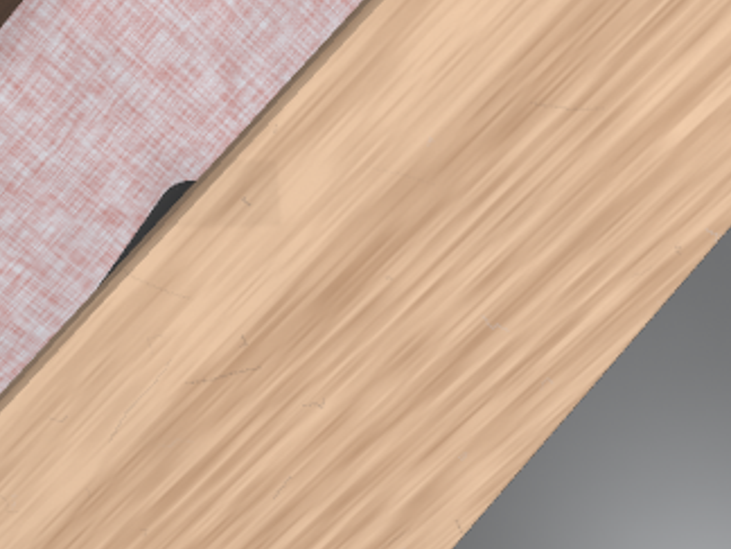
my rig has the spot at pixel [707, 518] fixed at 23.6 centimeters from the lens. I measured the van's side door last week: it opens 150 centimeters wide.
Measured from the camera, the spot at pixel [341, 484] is 23.5 centimeters away.
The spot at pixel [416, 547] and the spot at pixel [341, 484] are 2.5 centimeters apart.
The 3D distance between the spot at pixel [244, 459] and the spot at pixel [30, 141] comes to 80.3 centimeters.
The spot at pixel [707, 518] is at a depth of 23.6 centimeters.
